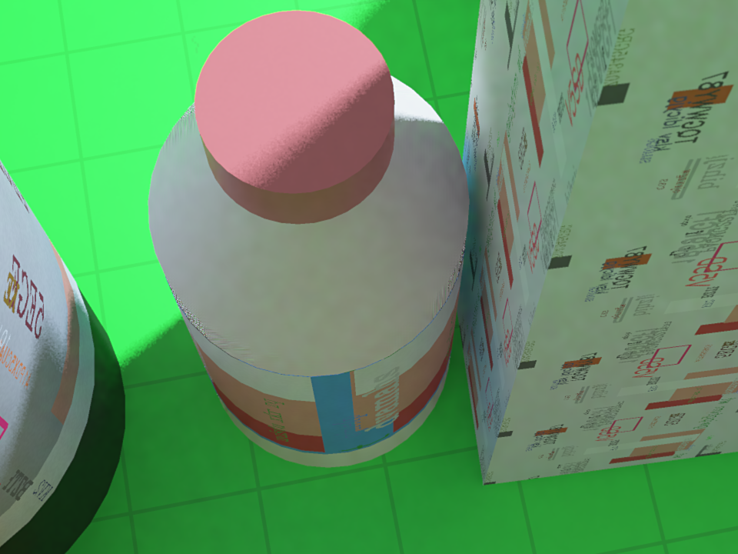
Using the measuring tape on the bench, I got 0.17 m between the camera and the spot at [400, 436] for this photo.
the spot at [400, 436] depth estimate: 0.17 m
